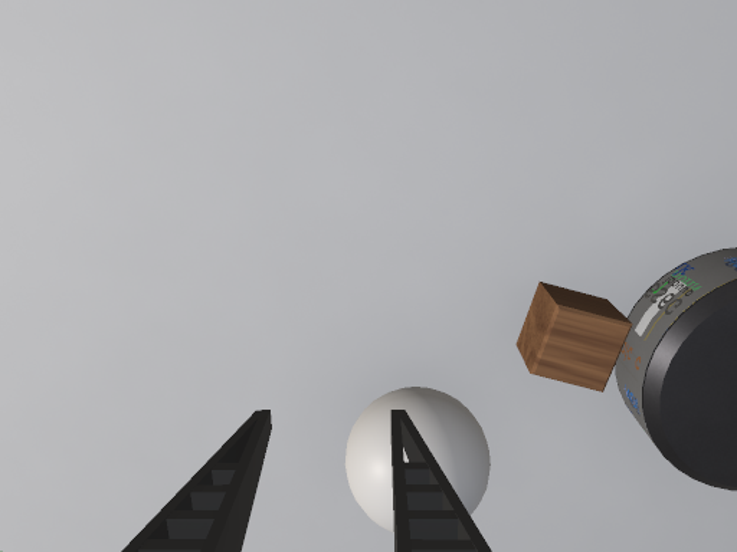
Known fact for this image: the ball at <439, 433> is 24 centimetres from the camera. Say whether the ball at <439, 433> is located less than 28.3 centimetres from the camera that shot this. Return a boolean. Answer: True
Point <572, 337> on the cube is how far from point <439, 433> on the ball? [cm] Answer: 6.8 centimetres.
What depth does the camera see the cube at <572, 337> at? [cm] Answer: 24.4 centimetres.
